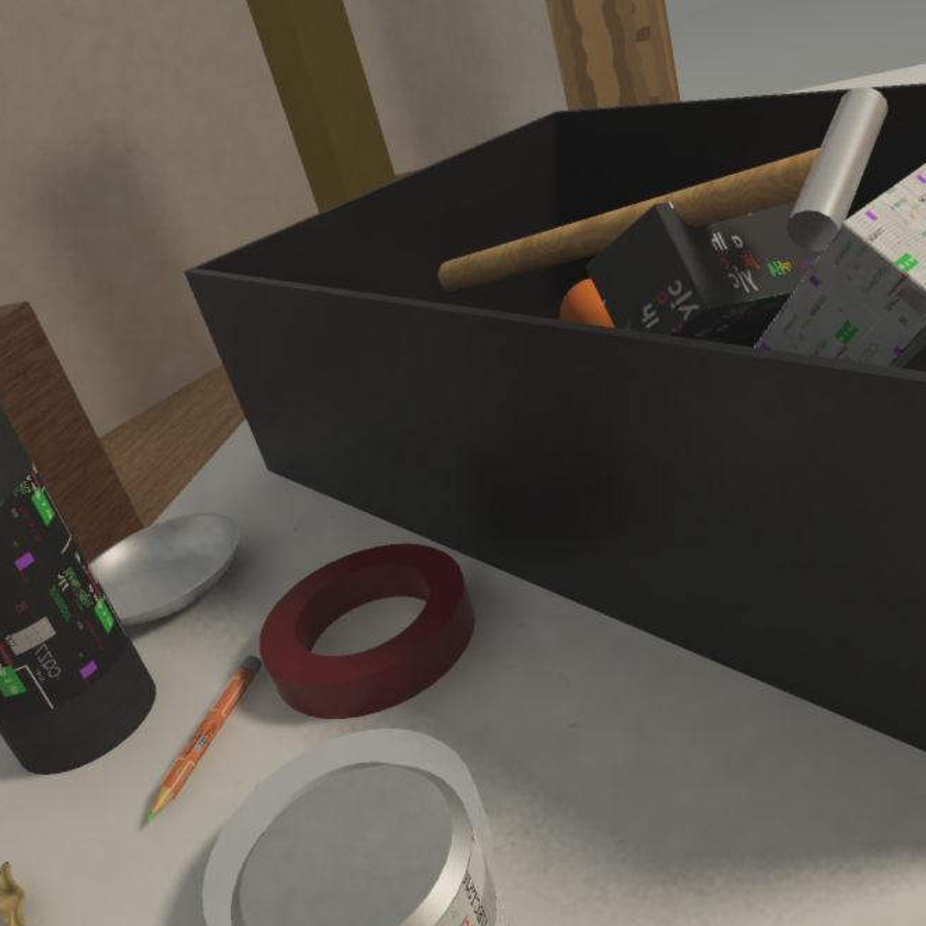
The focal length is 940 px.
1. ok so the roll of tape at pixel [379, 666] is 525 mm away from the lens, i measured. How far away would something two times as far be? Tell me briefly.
That comes to 1050 mm.
